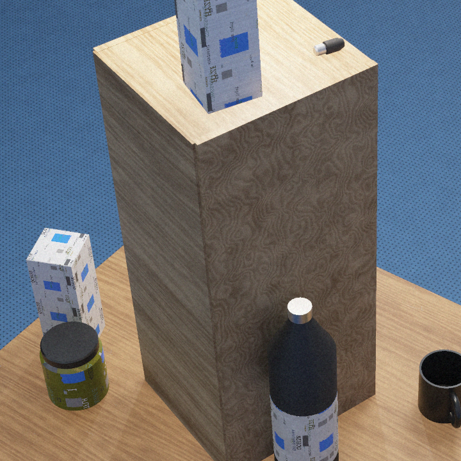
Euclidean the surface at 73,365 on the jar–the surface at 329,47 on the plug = 0.62 m
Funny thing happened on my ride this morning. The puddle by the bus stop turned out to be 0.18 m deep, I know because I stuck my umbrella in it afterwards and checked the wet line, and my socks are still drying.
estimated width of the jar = 0.09 m
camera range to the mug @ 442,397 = 1.92 m
